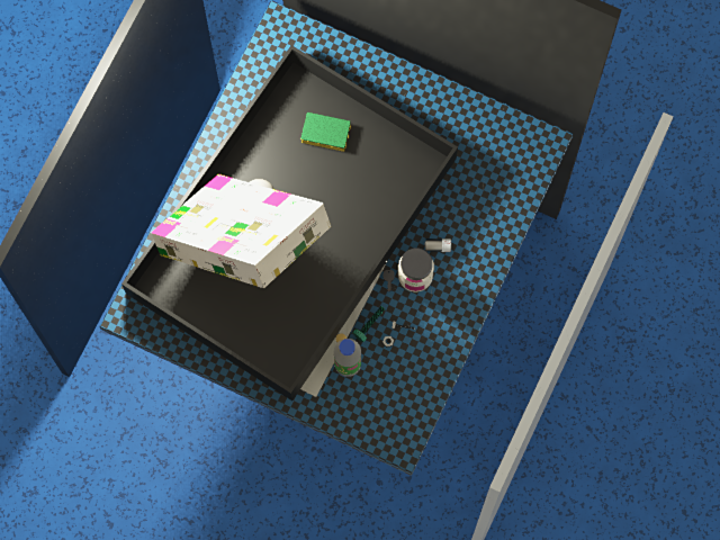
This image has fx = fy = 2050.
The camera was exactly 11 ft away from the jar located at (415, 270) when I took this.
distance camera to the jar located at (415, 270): 11 ft
